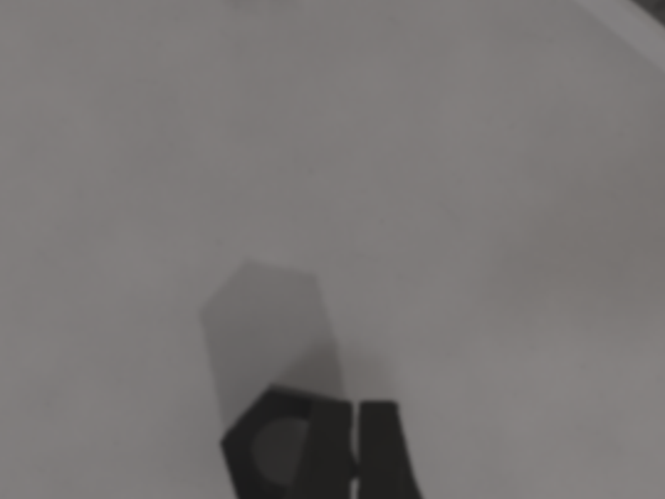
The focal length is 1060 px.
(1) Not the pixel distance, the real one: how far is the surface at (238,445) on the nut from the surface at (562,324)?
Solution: 7.6 cm
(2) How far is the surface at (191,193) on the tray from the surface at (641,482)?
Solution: 11.8 cm
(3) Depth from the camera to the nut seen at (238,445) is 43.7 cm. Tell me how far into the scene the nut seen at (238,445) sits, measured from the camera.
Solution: 43.7 cm
